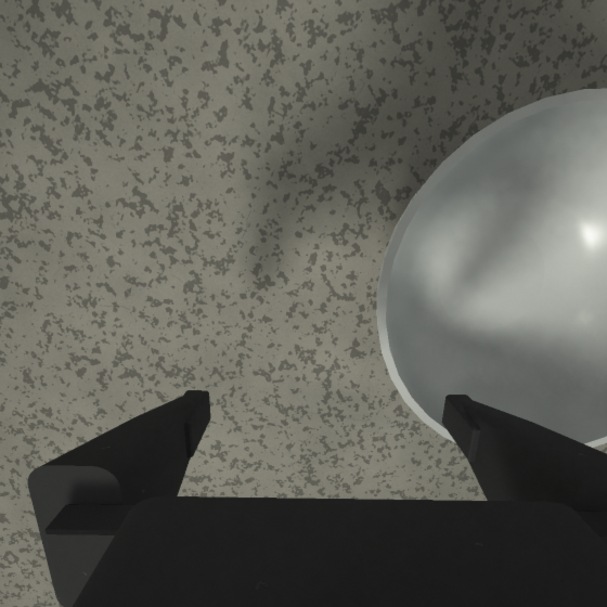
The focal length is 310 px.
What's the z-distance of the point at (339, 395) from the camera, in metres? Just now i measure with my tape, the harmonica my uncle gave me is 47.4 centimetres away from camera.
0.162 m from the camera.

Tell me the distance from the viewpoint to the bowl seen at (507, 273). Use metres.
Estimated at 0.143 m.

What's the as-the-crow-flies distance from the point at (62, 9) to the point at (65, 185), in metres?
~0.065 m

